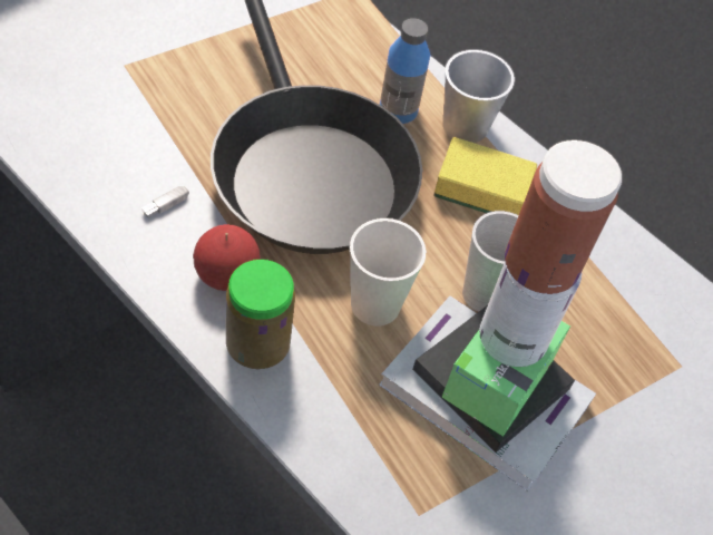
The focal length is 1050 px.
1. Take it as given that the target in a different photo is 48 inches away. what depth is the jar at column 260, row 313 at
38.7 inches.
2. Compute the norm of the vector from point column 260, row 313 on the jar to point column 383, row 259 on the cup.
7.2 inches.
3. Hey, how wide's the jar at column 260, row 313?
2.5 inches.
